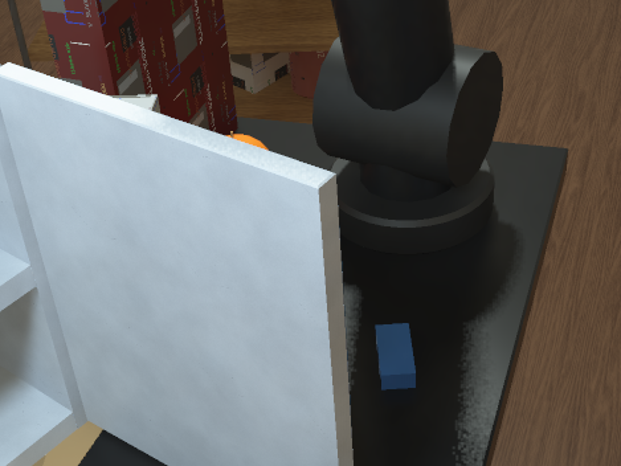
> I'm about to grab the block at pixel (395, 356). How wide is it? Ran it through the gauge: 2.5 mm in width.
Roughly 2.5 cm. The 2.5 mm figure must have the wrong number or unit.
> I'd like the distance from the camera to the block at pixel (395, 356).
82.2 cm
